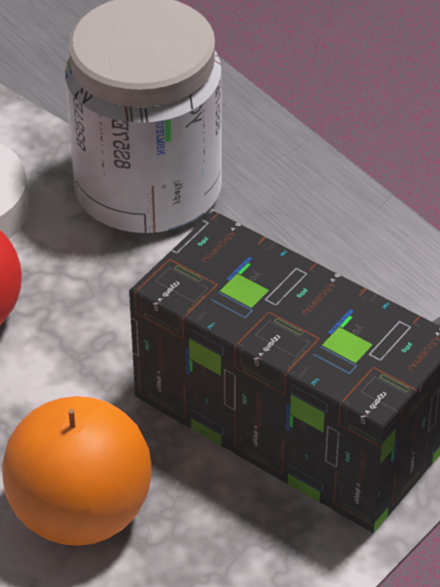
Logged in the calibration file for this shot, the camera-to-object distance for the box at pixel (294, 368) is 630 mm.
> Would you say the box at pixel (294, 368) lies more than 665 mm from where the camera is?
no
